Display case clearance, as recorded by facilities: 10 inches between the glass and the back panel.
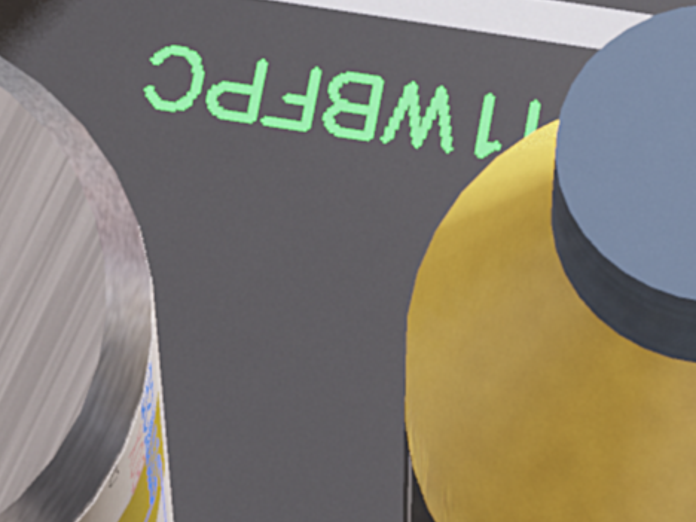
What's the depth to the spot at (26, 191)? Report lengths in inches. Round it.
19 inches
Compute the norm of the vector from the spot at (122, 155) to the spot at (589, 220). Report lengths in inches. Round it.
6 inches
